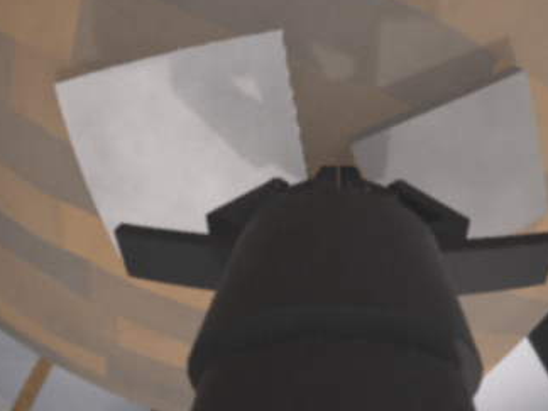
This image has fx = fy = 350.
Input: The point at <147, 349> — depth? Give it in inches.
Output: Approximately 9.1 in
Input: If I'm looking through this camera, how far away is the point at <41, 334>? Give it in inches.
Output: Approximately 10 in
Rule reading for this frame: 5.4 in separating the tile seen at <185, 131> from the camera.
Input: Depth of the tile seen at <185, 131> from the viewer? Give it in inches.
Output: 5.4 in
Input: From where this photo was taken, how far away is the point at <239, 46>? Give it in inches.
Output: Approximately 4.6 in
